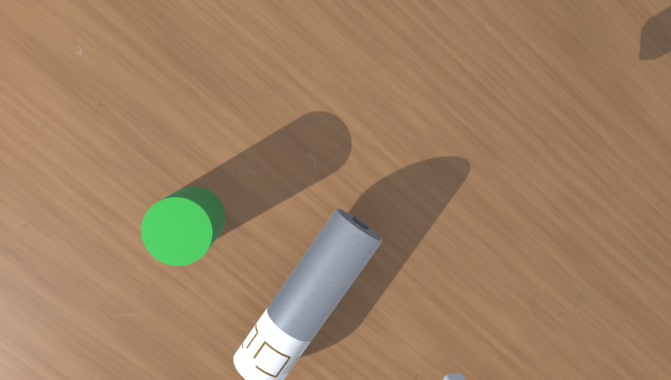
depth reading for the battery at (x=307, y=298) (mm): 179
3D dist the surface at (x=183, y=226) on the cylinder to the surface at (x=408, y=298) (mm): 93
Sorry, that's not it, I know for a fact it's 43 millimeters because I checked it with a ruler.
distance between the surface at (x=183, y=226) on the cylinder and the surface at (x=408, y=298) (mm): 43
